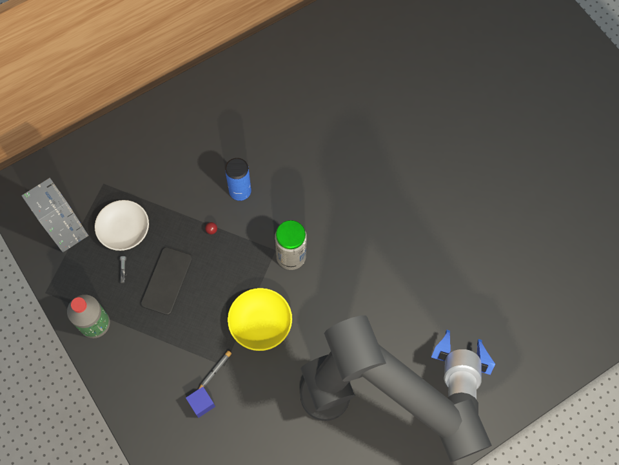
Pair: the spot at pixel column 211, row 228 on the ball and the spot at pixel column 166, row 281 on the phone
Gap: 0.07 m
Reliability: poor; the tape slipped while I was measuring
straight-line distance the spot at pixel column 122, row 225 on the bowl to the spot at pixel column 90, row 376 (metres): 0.36
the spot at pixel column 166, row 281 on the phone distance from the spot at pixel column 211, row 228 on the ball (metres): 0.16
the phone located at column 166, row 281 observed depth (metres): 1.98
